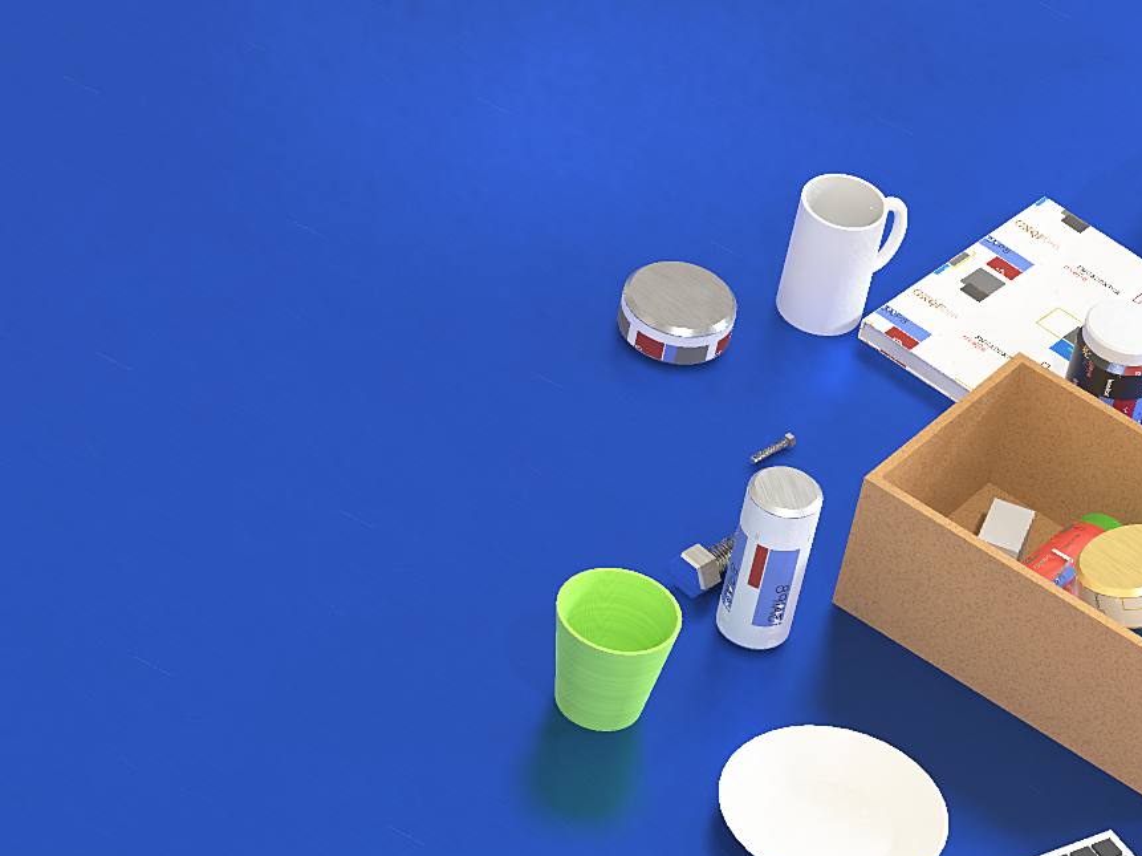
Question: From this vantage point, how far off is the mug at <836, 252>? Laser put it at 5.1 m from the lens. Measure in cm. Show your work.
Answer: Depth = 510.0 cm (given)
There's nothing to calculate: the depth is 510.0 cm.
